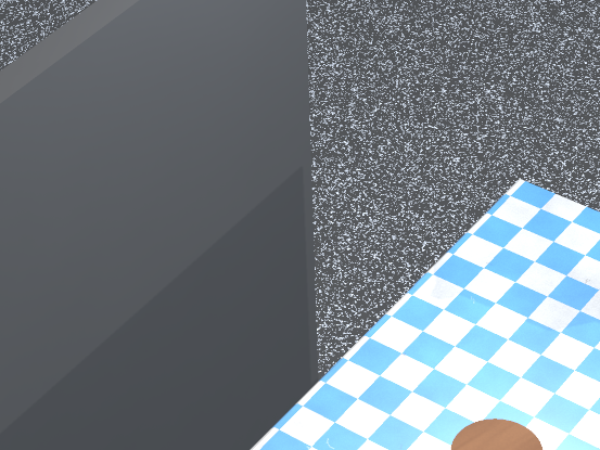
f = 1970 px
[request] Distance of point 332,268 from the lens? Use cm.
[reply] 250.5 cm
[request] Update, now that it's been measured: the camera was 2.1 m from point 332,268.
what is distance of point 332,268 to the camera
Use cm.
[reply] 210 cm
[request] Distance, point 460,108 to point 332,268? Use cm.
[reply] 31.3 cm
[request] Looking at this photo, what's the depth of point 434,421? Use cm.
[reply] 90.1 cm
